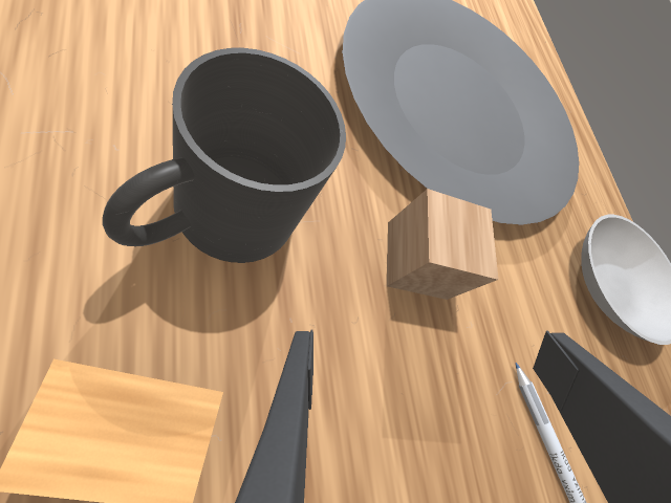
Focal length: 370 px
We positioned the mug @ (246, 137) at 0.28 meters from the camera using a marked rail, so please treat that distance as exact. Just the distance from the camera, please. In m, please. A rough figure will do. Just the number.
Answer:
0.28
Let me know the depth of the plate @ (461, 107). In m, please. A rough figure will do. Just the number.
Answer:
0.44
